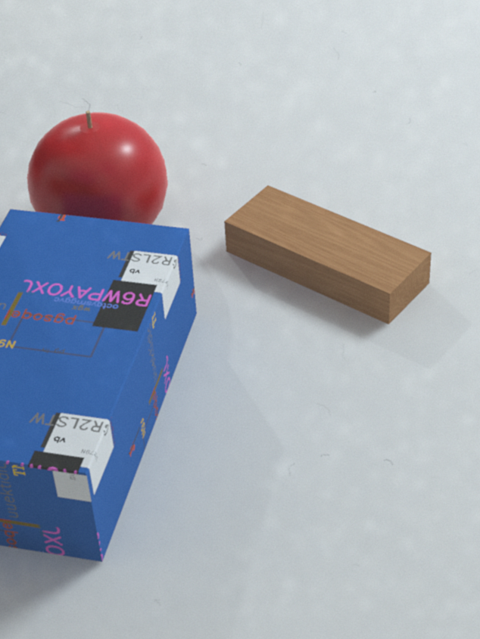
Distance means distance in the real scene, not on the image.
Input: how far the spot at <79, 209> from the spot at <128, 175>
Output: Straight line: 32 mm.
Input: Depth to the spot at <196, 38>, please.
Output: Around 968 mm.
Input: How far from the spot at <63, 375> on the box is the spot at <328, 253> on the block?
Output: Estimated: 188 mm.
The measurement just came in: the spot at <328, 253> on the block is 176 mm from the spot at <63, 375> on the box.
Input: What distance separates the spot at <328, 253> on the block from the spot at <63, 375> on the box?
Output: I get 176 mm.
